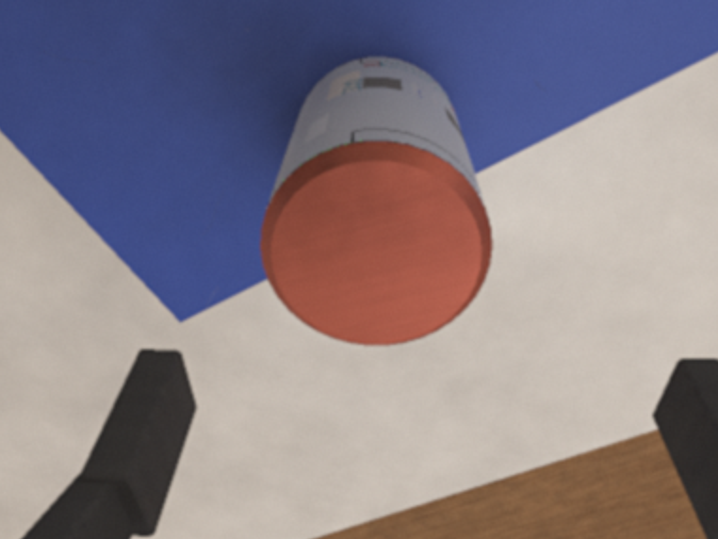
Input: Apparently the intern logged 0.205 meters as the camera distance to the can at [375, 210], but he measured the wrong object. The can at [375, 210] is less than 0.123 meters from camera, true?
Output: No.
